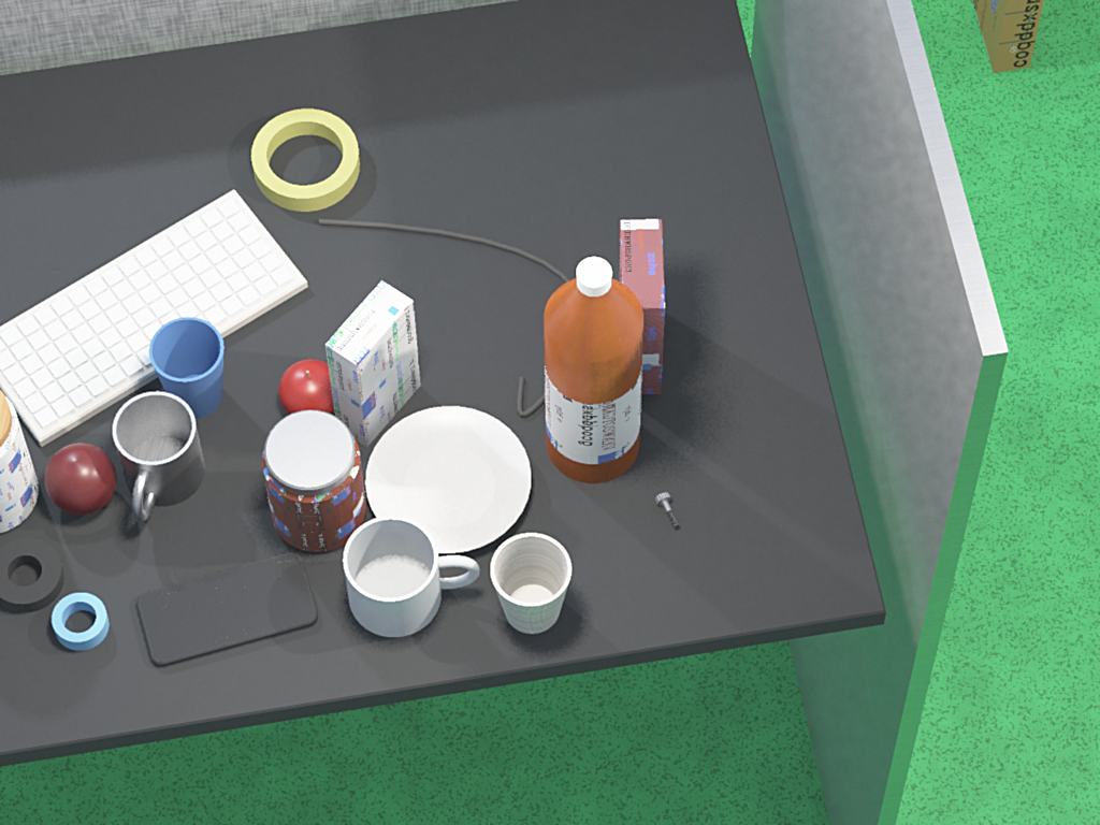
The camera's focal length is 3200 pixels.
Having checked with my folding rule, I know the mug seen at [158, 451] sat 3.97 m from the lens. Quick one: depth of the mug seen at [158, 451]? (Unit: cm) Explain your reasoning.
Depth ≈ 397.0 cm (given)
Answer: 397.0 cm
